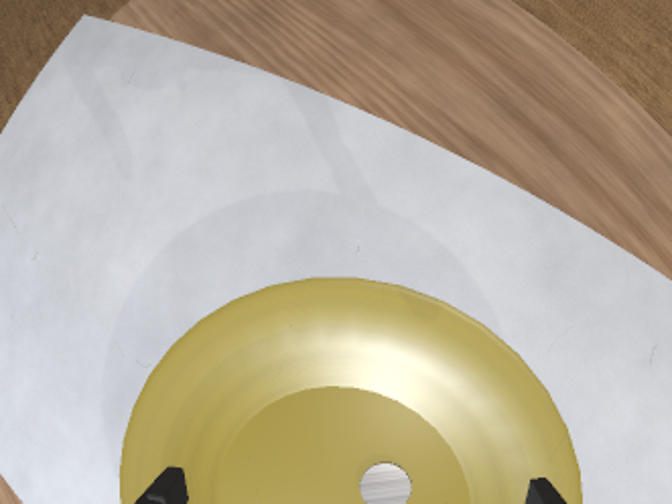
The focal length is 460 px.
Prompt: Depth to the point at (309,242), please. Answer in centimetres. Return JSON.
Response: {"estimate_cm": 21.1}

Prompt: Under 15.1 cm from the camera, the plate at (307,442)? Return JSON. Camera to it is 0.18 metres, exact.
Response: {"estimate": false}

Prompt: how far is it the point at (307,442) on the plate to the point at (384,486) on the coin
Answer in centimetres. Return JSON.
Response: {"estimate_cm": 3.7}

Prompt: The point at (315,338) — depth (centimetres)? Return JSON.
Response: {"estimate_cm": 18.2}

